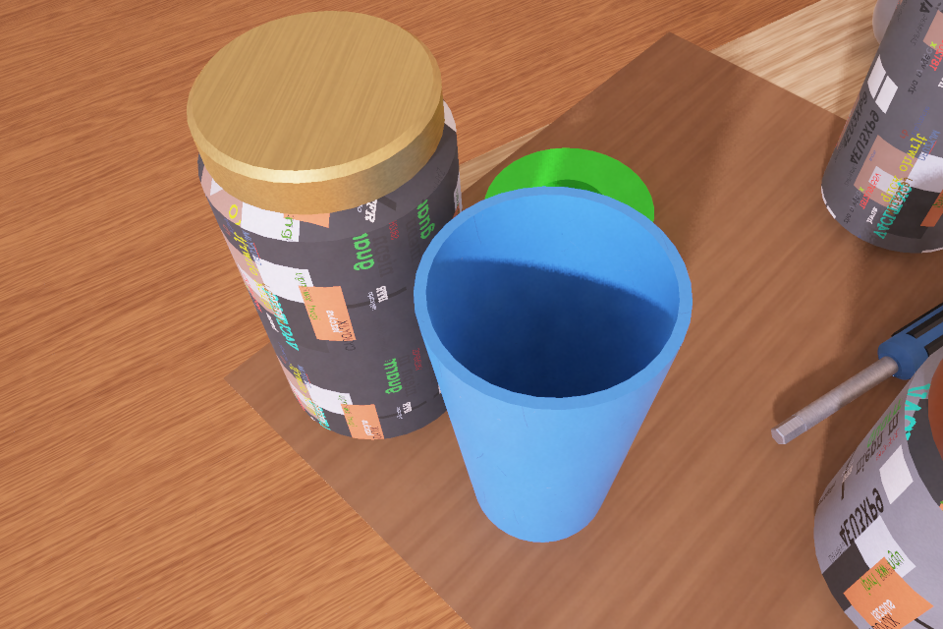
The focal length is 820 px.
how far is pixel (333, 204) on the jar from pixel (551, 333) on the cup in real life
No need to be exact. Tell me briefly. Around 9 centimeters, point to point.
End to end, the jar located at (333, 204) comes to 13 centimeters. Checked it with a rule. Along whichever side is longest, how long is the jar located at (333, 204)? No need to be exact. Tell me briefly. Based on your figure, 13 centimeters.
